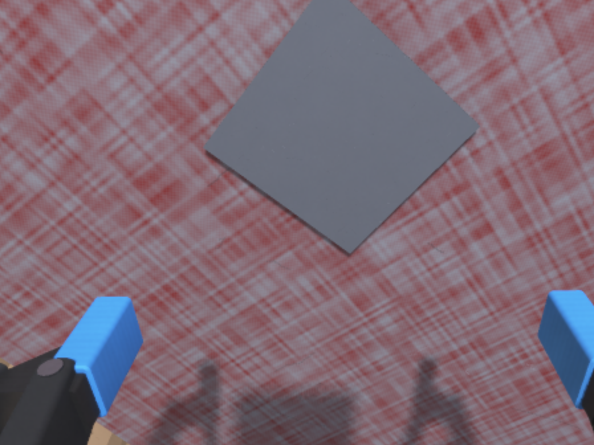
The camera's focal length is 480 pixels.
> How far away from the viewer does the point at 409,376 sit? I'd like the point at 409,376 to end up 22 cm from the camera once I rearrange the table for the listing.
26.5 cm
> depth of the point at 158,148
21 cm
